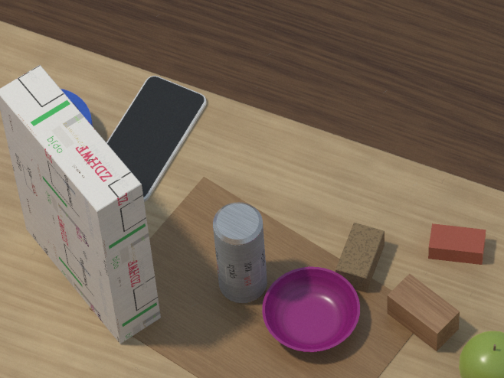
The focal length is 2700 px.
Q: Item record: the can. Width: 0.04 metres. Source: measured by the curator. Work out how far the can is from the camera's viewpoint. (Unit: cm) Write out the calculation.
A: True size ≈ 4.0 cm (from the question)
Opposite edges: (216, 255), (264, 250)
Size in the image = √((264 - 216)² + (255 - 250)²) = 48 px
Depth = focal length × true size / size in the image = 2700 × 4.0 / 48 = 225.0 cm
